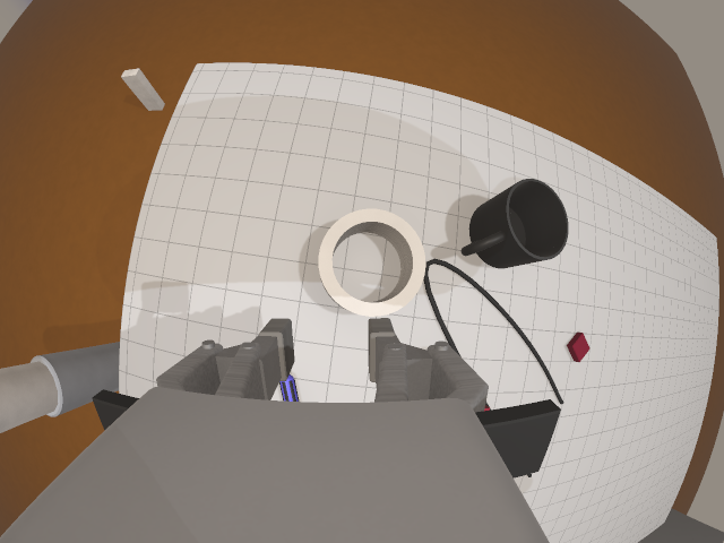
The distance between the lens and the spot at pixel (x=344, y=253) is 0.328 m.
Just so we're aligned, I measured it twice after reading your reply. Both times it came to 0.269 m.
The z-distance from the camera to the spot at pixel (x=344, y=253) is 0.269 m.
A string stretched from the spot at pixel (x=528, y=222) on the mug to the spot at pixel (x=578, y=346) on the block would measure 0.154 m.
